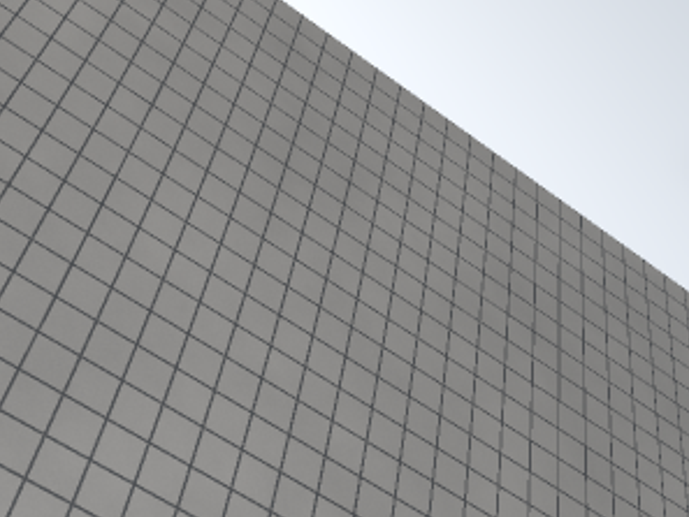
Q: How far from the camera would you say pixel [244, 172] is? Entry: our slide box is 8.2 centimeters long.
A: Approximately 34.6 centimeters.
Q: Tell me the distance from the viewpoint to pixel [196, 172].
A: Approximately 33.1 centimeters.
